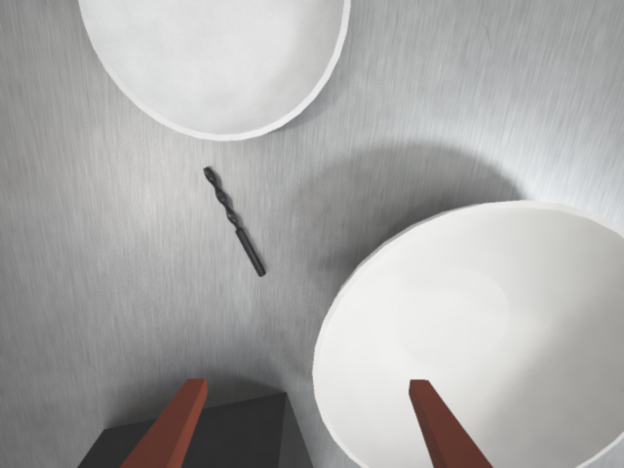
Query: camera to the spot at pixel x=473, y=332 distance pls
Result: 22.8 centimeters.
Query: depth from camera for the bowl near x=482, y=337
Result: 22.9 centimeters.
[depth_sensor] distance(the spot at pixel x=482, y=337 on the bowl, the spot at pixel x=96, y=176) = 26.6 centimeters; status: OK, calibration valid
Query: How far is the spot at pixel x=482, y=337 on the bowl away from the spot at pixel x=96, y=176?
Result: 26.6 centimeters.
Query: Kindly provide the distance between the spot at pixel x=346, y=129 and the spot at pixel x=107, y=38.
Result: 12.3 centimeters.
